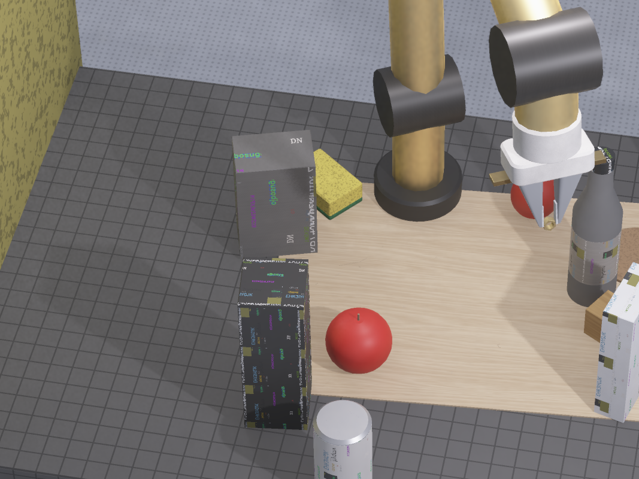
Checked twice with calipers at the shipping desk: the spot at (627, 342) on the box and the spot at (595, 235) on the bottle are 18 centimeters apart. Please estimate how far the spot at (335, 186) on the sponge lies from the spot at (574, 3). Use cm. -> 161 centimeters
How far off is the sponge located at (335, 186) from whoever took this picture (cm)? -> 326 centimeters
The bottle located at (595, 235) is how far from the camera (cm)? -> 307 centimeters
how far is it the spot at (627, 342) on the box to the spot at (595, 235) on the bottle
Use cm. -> 18 centimeters
